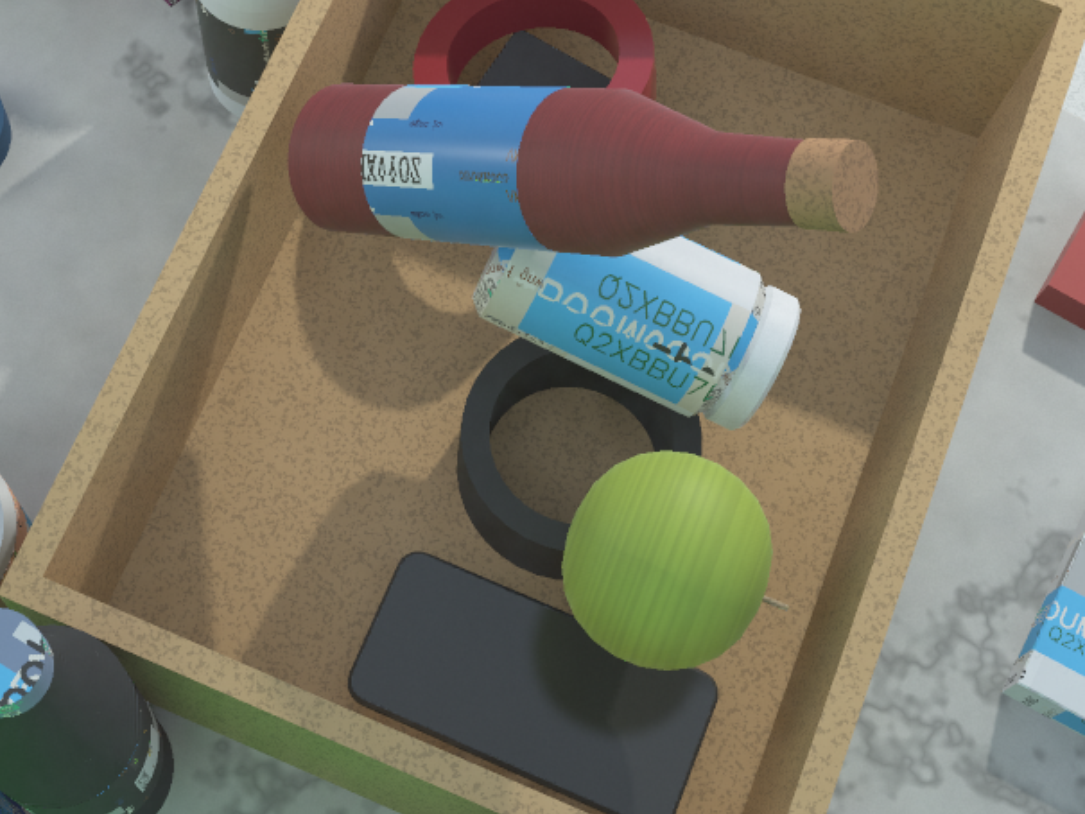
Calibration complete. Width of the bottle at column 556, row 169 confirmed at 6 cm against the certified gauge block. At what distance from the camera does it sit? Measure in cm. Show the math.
Actual span ~ 6.0 cm (given)
Edge pixels: (581, 252), (585, 88)
Span in pixels = sqrt((585 - 581)**2 + (252 - 88)**2) = 164 px
Focal length ~ 1890 px
Depth = focal length * actual span / span in pixels = 1890 * 6.0 / 164 = 69.1 cm
